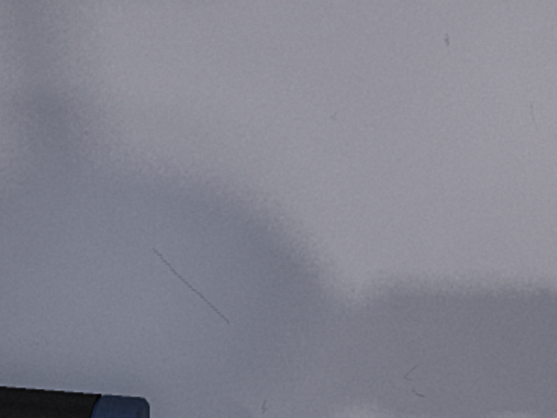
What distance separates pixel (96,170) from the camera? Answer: About 0.194 m
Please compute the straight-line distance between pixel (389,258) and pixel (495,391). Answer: About 0.039 m
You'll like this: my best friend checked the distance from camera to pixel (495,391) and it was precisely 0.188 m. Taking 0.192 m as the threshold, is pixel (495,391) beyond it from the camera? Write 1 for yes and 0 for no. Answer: 0
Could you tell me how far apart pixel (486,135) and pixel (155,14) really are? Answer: About 0.07 m
